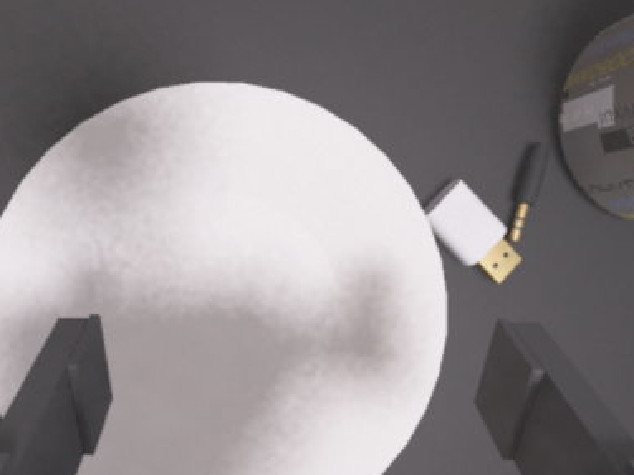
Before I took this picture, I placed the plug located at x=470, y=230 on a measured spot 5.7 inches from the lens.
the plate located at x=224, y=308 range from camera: 5.3 inches
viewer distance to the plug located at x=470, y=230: 5.7 inches
